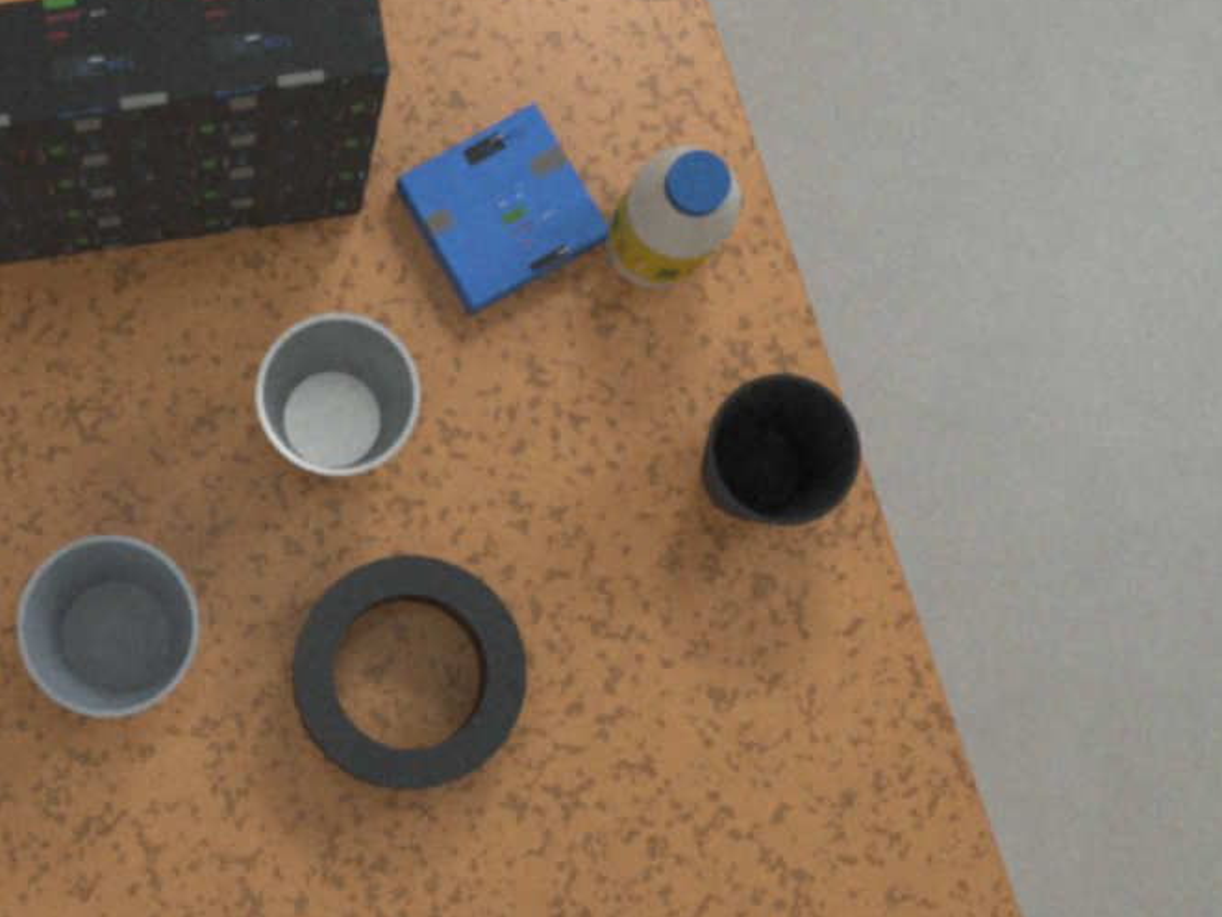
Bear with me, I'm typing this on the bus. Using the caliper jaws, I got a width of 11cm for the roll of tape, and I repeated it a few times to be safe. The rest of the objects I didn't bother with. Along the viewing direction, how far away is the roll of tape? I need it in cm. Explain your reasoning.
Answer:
Actual size = 11.0 cm (as stated)
Edge pixels: (293, 672), (526, 672)
Size in the image = 526 − 293 = 233 px
Focal length ≈ 2770 px
Depth = focal length × actual size ÷ size in the image = 2770 × 11.0 ÷ 233 = 130.8 cm
